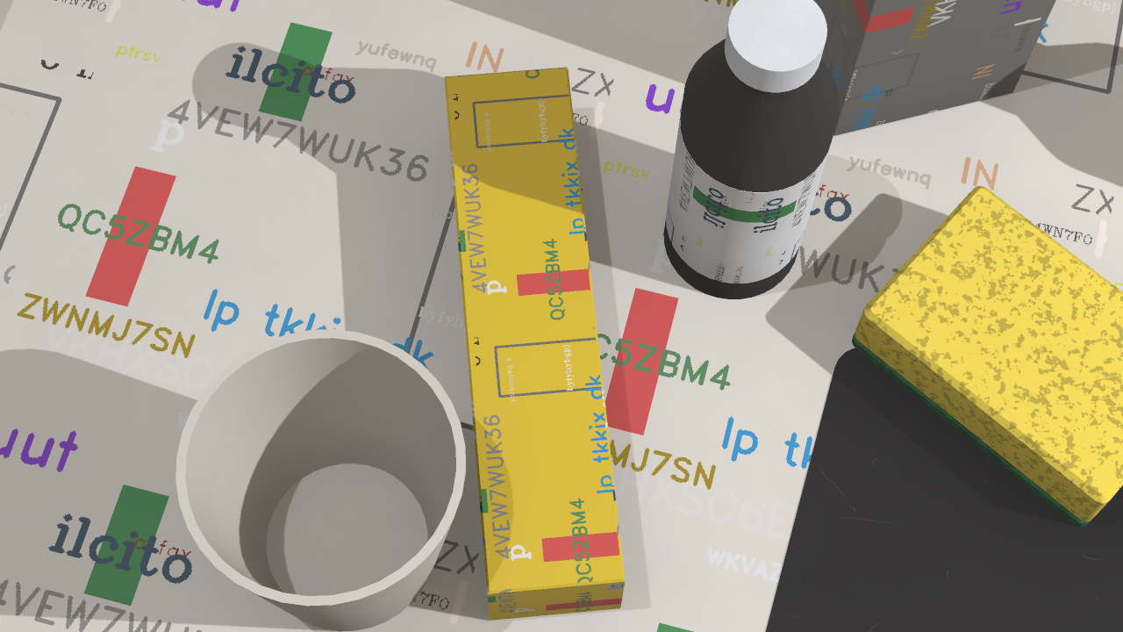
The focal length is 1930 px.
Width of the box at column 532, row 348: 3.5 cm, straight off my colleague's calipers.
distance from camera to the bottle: 47.2 cm
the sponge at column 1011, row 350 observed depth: 52 cm
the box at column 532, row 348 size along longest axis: 15.2 cm
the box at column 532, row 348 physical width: 3.5 cm
